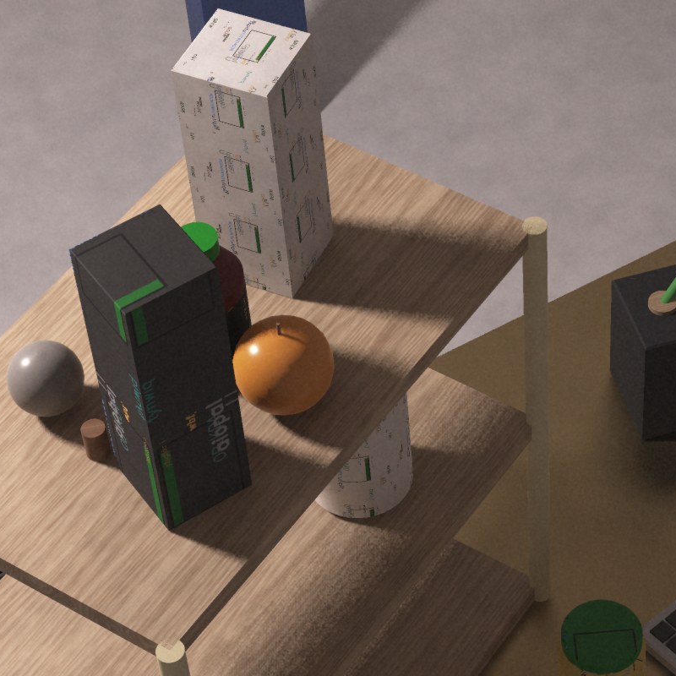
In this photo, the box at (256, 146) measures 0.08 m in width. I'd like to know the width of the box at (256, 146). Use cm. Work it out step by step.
True size = 8.0 cm (as stated)
There's nothing to calculate: the width is 8.0 cm.
